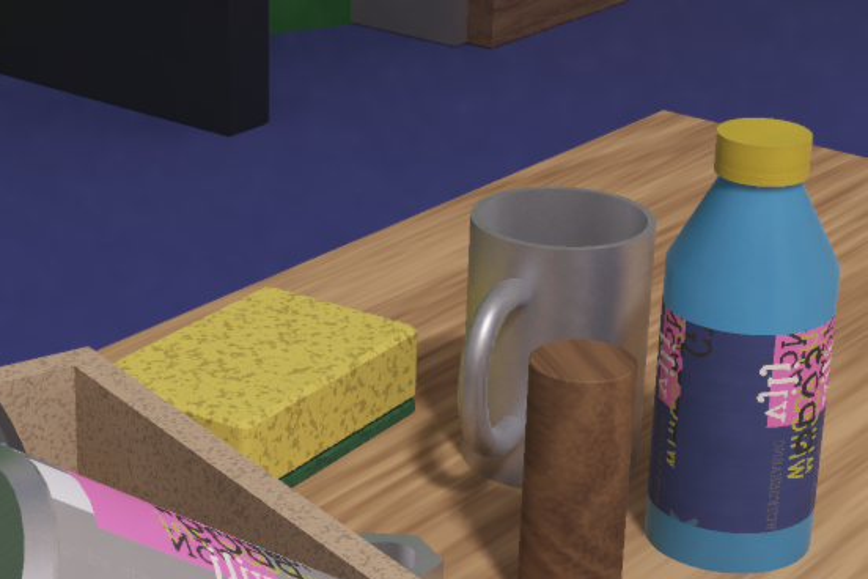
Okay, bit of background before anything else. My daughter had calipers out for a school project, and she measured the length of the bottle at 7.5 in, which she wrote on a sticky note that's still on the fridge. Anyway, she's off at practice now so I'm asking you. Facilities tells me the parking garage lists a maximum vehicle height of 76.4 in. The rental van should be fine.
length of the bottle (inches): 7.5
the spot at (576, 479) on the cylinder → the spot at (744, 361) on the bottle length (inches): 3.5
